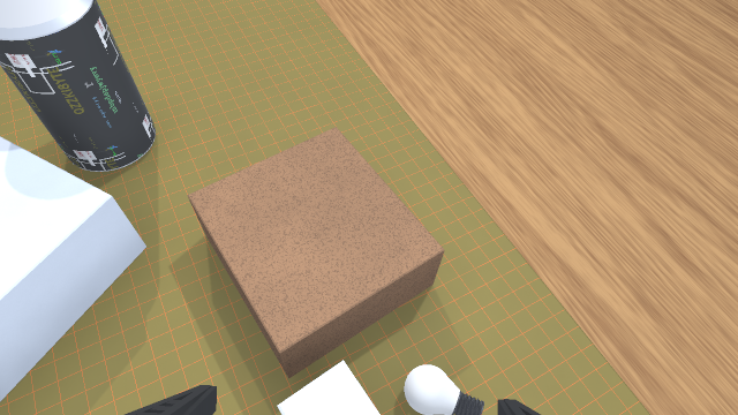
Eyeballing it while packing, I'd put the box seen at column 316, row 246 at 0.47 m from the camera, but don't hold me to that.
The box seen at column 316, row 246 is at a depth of 0.273 m.
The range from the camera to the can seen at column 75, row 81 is 0.29 m.
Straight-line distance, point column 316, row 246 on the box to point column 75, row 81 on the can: 0.18 m.
